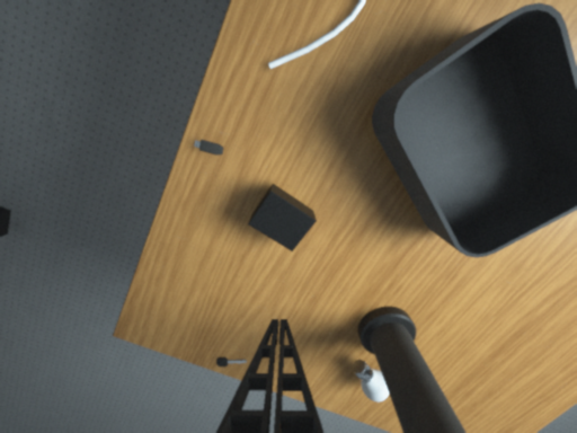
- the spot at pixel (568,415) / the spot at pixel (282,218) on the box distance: 2324 mm
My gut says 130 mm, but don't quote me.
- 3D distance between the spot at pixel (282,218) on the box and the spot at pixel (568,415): 2324 mm
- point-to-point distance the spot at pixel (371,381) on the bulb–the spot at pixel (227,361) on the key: 247 mm
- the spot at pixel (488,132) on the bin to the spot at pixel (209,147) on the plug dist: 344 mm
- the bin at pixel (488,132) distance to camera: 304 mm
